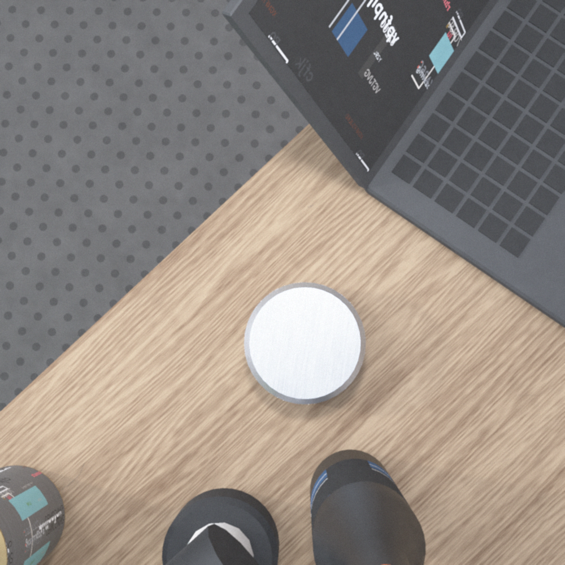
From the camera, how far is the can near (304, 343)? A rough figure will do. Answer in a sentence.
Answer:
The can near (304, 343) sits about 0.49 m away.
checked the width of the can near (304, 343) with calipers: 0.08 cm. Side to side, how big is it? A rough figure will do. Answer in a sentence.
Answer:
I think there's been a mix-up: it looks like 0.08 m, not 0.08 cm.
